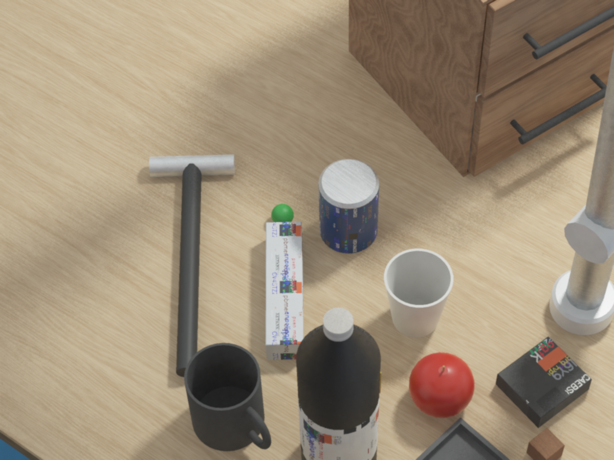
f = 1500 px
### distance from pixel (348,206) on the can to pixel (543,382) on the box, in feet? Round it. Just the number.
1

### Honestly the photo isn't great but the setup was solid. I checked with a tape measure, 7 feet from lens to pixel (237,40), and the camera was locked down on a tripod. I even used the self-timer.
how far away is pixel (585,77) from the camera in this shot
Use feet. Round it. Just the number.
6

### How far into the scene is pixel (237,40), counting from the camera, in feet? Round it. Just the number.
7

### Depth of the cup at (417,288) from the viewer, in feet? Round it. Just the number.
6

